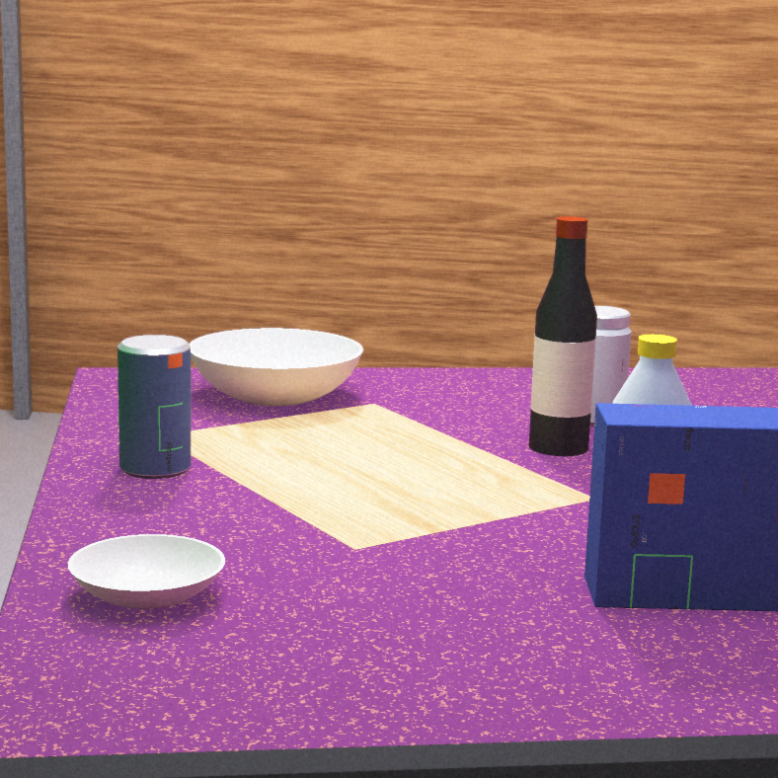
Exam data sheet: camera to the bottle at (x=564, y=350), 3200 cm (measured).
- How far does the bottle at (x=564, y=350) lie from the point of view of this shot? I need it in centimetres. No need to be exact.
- 3200 cm can't be right. It looks like about 150 cm.
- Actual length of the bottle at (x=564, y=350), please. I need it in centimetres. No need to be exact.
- 24 cm
